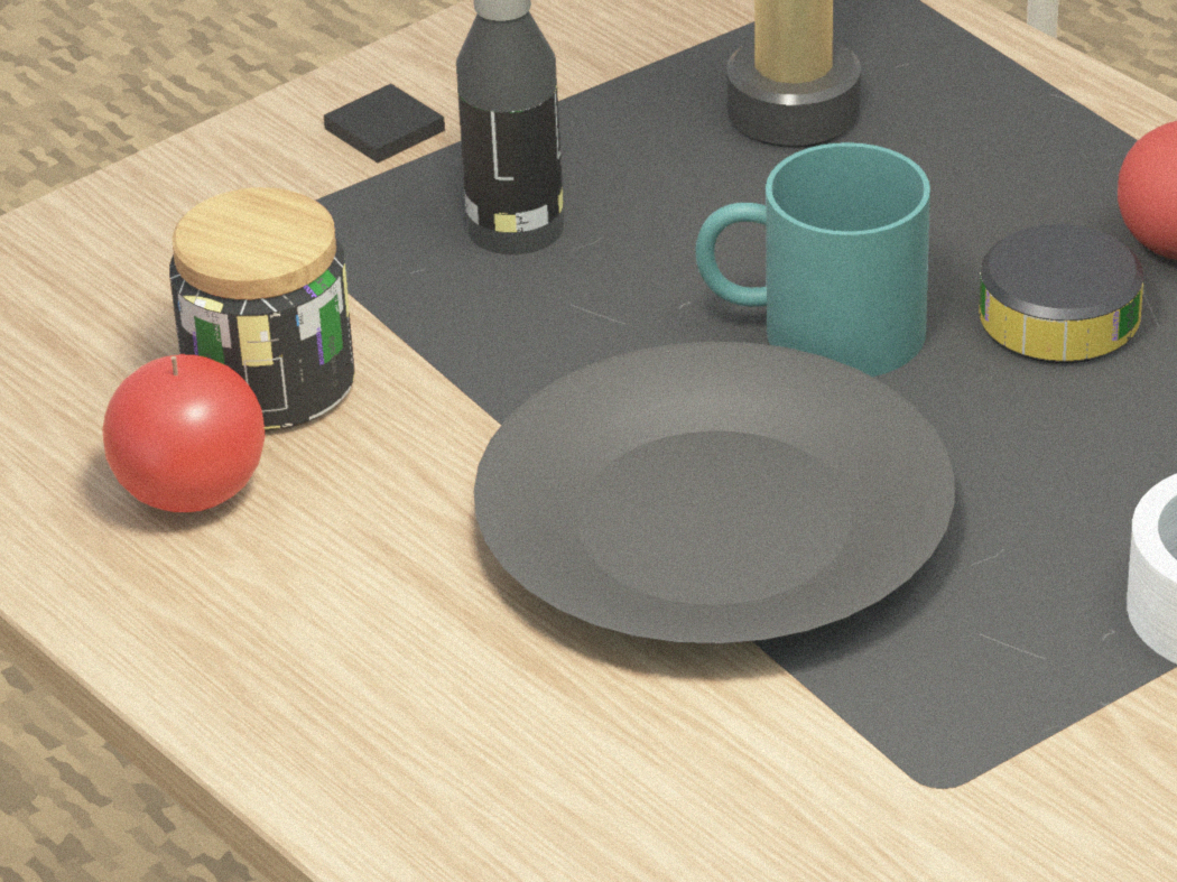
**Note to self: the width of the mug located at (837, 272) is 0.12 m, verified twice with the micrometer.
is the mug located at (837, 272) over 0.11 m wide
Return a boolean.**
True

